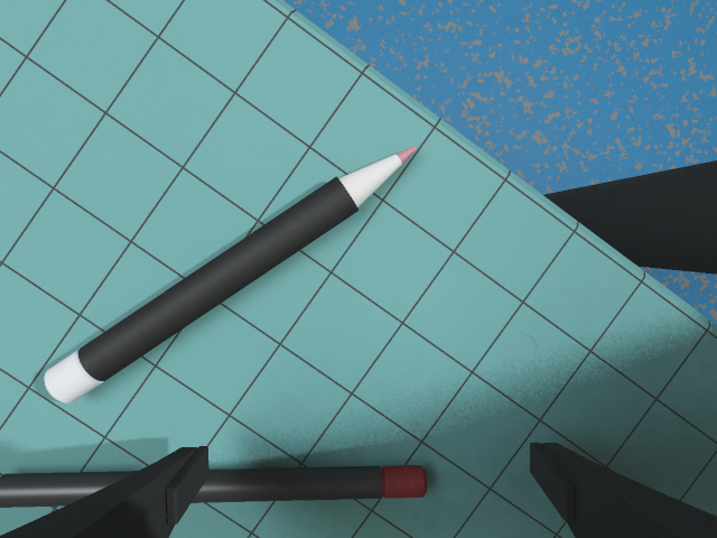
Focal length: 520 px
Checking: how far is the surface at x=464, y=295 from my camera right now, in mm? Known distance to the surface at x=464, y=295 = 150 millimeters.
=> 150 millimeters.
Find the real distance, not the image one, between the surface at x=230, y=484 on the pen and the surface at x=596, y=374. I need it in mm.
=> 110 millimeters.
